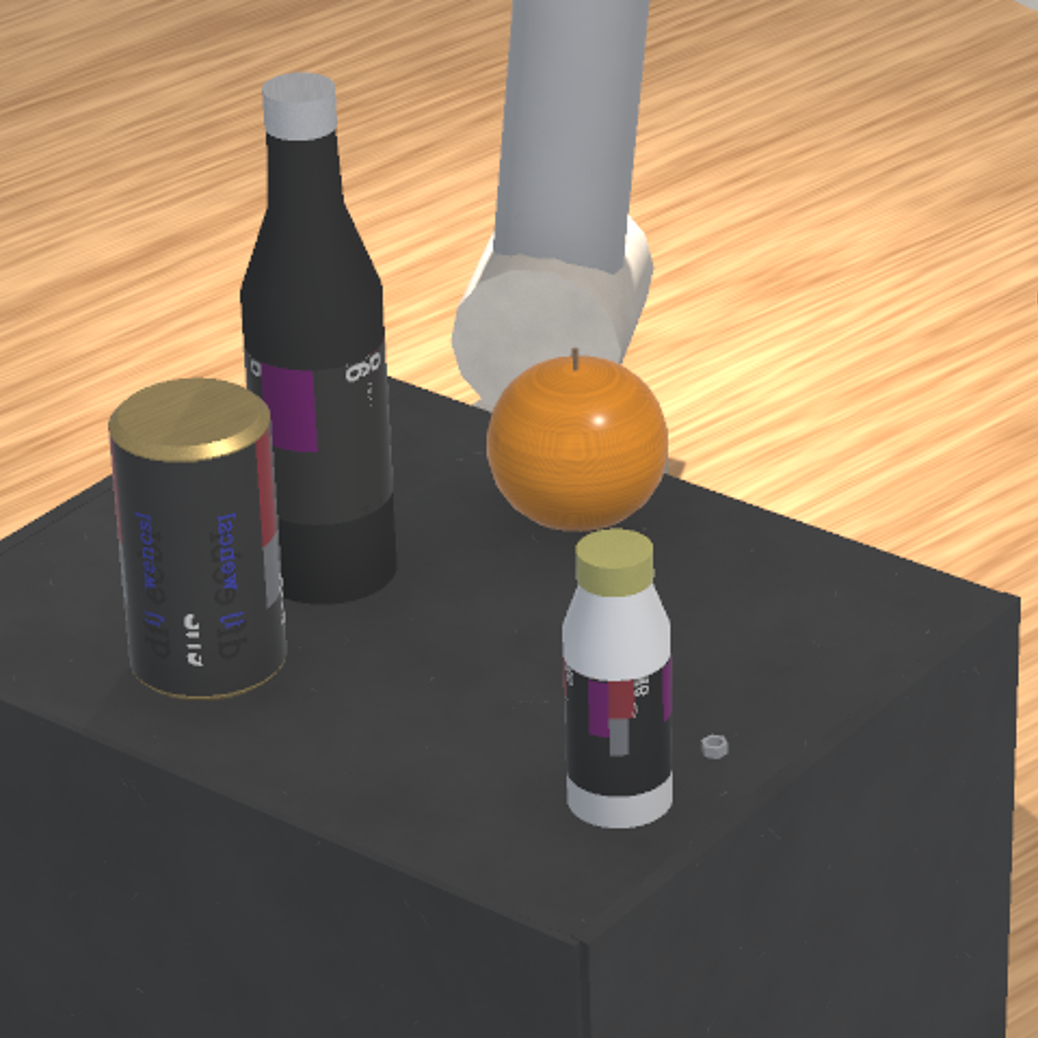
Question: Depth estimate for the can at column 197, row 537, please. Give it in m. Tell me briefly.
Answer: 1.71 meters or so.

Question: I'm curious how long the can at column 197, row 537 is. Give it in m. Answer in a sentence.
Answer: My estimate is 0.13 meters.

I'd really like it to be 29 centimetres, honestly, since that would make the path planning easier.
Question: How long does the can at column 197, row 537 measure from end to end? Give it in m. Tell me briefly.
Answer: Approximately 0.13 meters.

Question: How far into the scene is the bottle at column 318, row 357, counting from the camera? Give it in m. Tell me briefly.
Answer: About 1.76 meters from the camera.

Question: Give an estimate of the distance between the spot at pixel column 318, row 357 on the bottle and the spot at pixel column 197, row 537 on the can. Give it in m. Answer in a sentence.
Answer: My estimate is 0.1 meters.

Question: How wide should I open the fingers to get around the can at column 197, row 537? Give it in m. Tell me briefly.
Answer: roughly 0.07 meters

